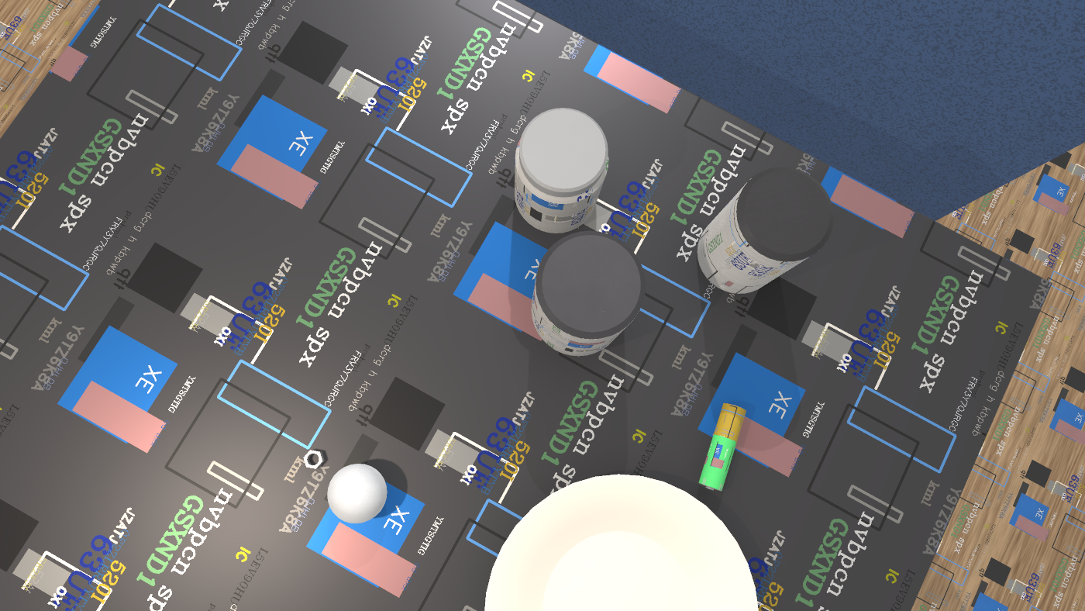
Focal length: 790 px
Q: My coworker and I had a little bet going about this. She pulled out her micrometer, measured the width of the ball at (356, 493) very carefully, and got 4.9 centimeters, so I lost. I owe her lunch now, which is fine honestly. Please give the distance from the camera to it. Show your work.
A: Real span: about 4.9 cm, as given
Edge pixels: (327, 493), (386, 493)
Span in pixels = 386 - 327 = 59 px
Distance = focal length * real span / span in pixels = 790 * 4.9 / 59 = 65.6 cm
